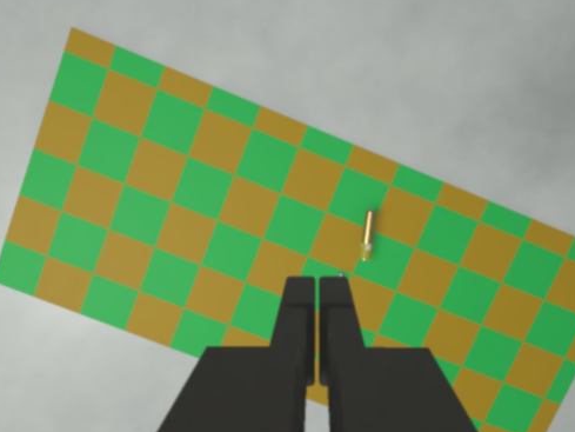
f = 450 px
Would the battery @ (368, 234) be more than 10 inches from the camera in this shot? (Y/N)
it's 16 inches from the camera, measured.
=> Y
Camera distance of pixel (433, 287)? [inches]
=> 16.6
